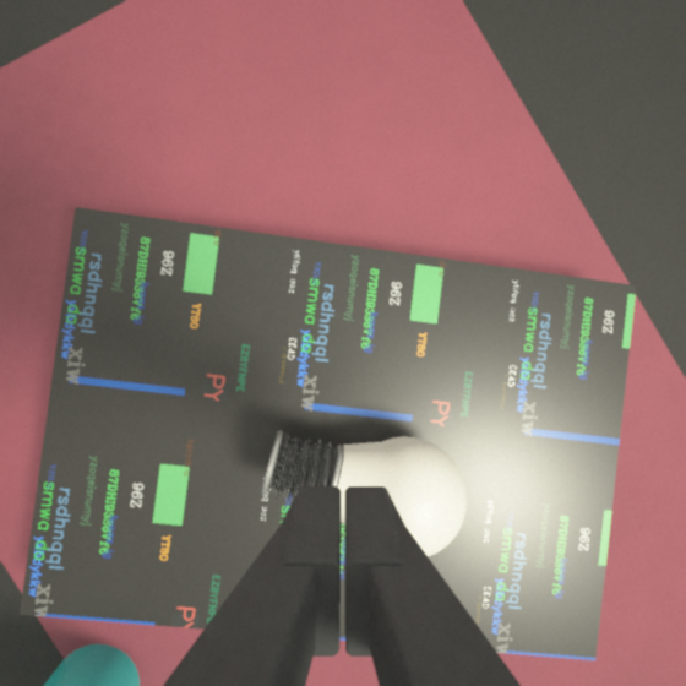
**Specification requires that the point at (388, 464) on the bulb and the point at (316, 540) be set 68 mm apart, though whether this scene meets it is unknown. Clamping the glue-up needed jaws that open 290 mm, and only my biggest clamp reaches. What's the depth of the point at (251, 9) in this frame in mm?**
251 mm

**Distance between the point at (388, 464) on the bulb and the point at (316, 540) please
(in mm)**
88 mm

